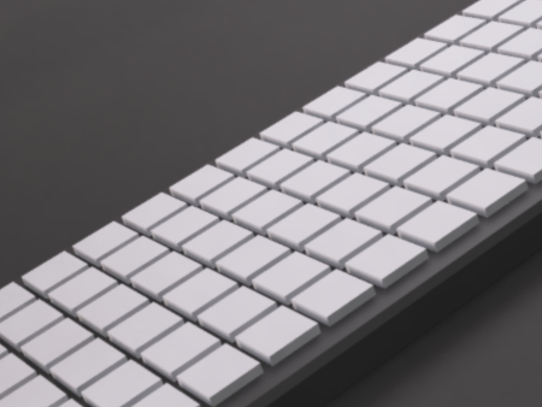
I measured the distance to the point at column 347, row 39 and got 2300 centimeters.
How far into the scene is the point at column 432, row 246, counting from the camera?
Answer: 37 centimeters
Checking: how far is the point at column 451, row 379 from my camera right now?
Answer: 34.3 centimeters
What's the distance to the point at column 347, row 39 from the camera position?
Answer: I think there's been a mix-up: it looks like 56.1 centimeters, not 2300 centimeters.
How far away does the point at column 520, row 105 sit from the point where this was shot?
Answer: 42.3 centimeters
